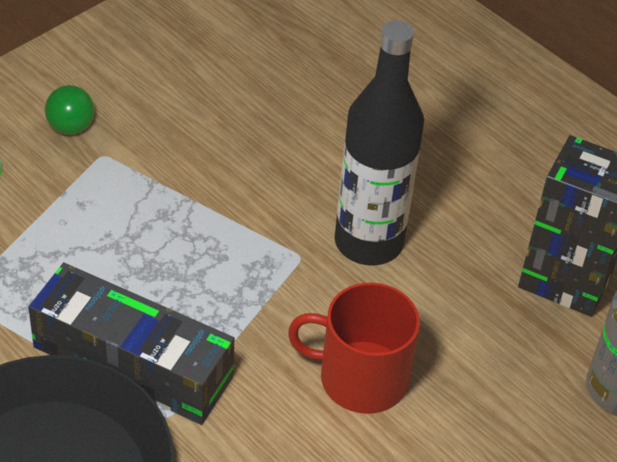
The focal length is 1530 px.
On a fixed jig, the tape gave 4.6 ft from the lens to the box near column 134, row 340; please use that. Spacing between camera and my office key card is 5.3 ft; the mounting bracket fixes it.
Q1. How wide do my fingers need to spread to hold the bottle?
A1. 0.2 ft wide.

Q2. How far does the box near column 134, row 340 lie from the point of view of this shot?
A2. That's 4.6 ft.

